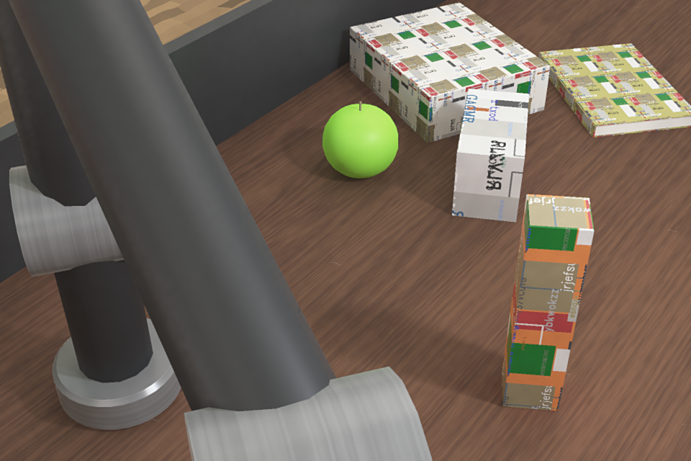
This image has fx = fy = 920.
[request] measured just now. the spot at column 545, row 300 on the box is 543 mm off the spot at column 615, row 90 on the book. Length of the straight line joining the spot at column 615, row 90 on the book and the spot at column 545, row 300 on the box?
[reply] 543 mm.
